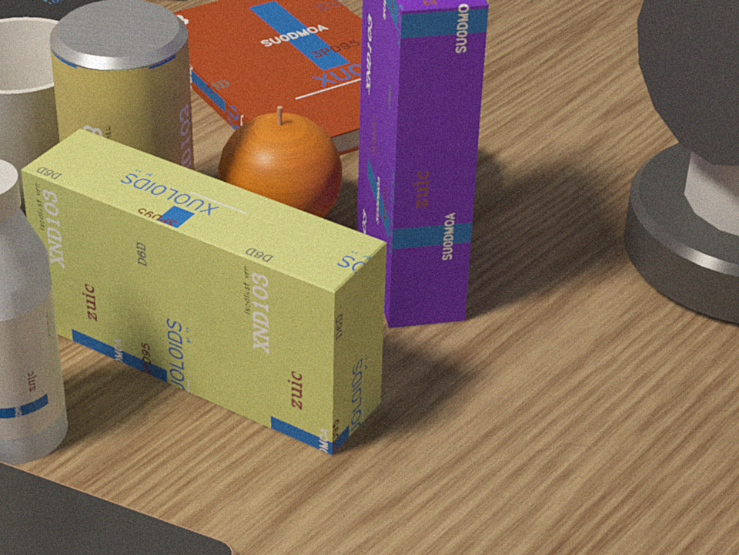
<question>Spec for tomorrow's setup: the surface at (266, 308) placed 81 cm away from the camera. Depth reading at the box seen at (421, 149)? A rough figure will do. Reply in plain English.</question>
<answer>Depth: 74 cm.</answer>
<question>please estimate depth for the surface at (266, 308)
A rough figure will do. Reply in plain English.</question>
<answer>It's 70 cm away.</answer>
